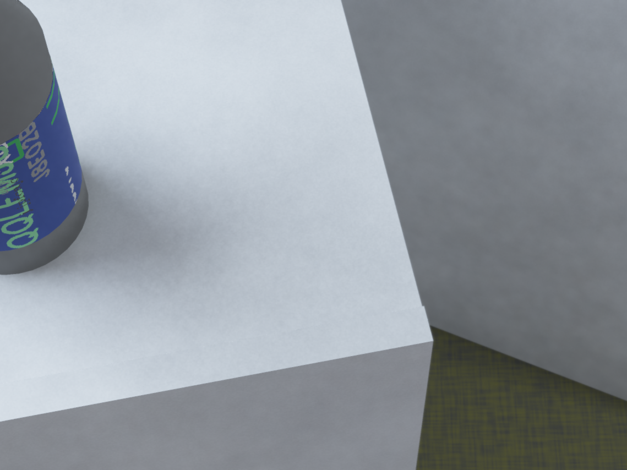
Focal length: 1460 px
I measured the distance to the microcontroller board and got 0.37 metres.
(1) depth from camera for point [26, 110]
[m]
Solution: Depth: 0.393 metres.
